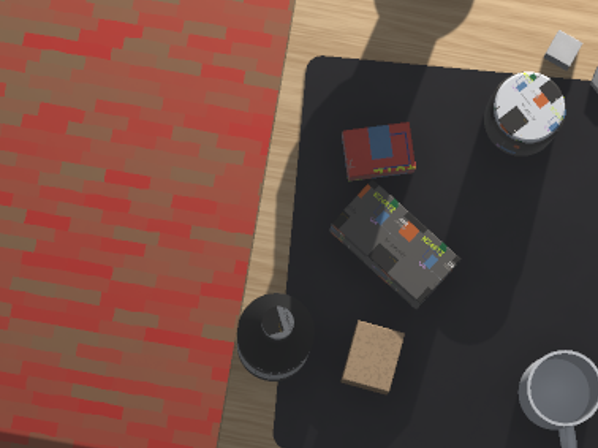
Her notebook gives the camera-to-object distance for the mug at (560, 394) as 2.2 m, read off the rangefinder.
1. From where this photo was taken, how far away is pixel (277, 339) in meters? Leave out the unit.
2
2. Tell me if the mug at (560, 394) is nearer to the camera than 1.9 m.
nope
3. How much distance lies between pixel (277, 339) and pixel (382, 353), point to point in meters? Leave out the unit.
0.18
